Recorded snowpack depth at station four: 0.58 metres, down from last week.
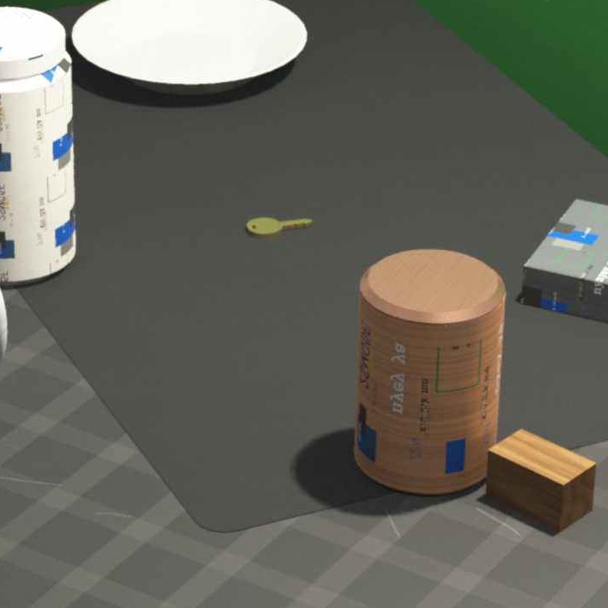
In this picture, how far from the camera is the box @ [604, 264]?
Measured from the camera, the box @ [604, 264] is 1.63 metres away.
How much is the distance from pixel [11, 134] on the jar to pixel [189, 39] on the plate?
The distance from pixel [11, 134] on the jar to pixel [189, 39] on the plate is 0.37 metres.
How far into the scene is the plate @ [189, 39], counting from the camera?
Measured from the camera, the plate @ [189, 39] is 1.94 metres away.
